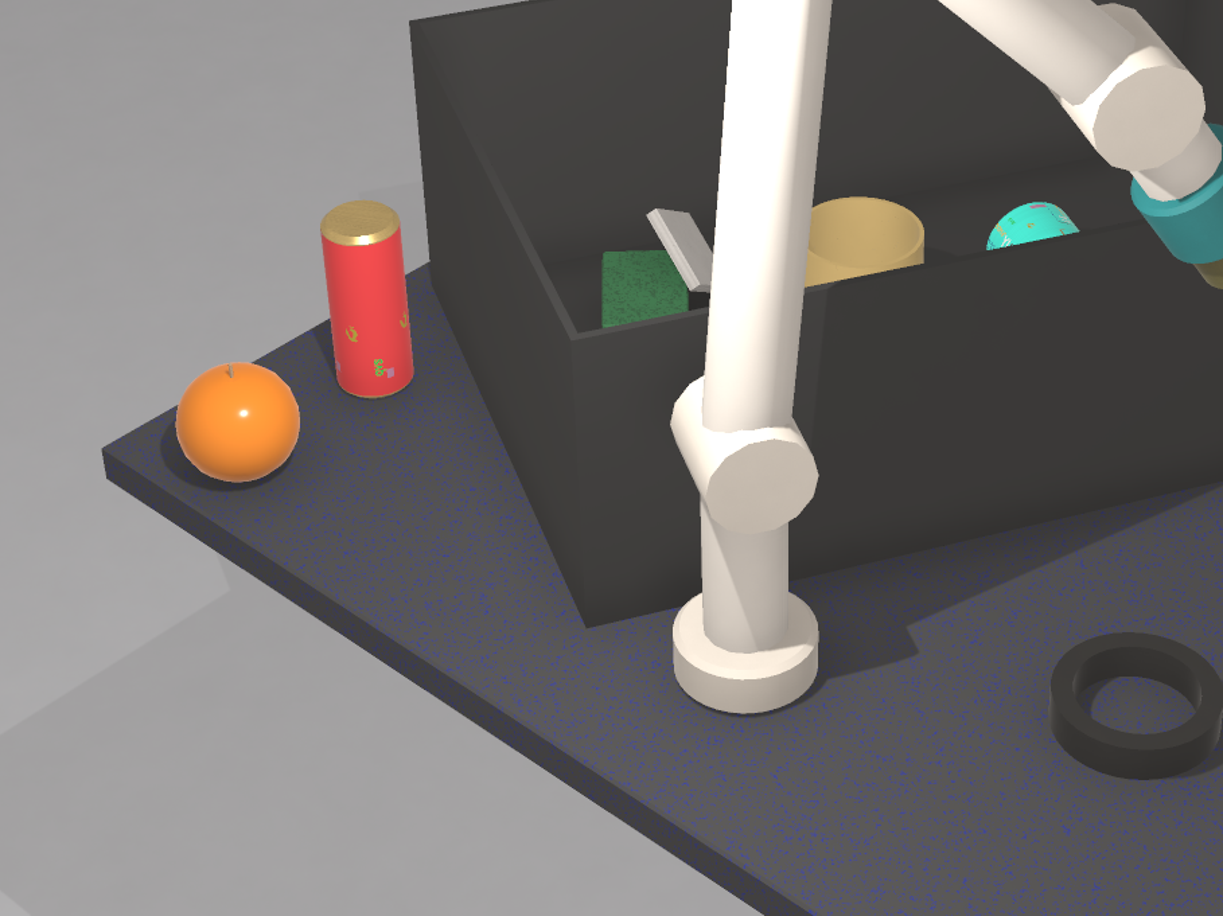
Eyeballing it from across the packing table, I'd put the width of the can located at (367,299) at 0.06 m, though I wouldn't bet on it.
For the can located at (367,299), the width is 0.05 m.
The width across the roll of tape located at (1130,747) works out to 0.1 m.
